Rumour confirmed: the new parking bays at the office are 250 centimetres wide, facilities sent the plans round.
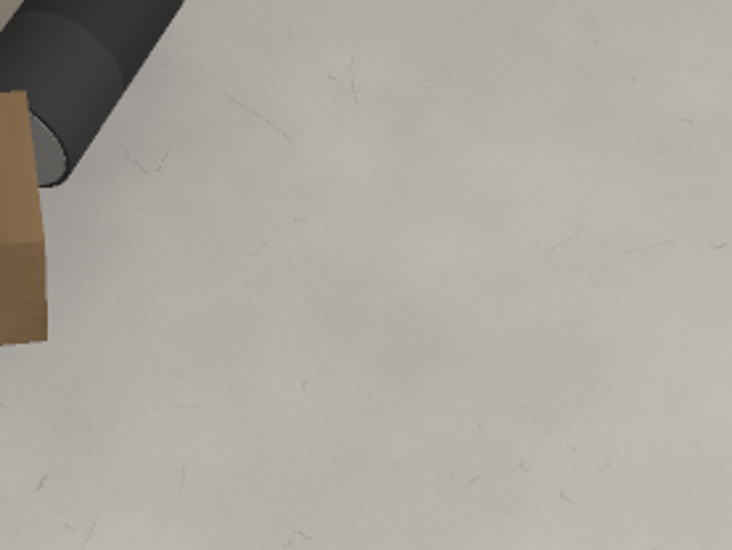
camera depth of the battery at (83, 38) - 31 centimetres
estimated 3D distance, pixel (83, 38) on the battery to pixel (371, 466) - 9 centimetres
